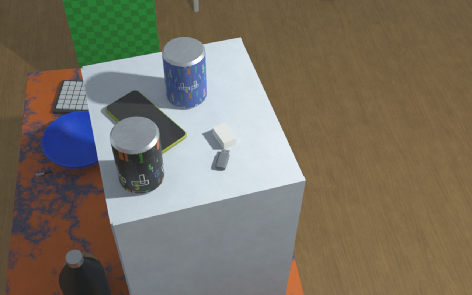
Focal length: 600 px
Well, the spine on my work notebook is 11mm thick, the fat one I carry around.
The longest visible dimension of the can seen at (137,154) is 124mm.
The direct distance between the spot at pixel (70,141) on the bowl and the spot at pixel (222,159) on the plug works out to 811mm.
